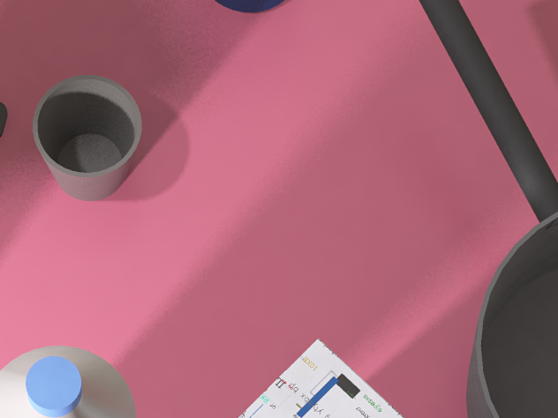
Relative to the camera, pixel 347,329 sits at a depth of 2.2 m.
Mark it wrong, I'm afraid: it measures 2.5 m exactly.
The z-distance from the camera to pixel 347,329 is 2.5 m.
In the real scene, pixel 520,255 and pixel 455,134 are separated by 0.17 m, point to point.
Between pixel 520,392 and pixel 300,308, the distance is 0.17 m.
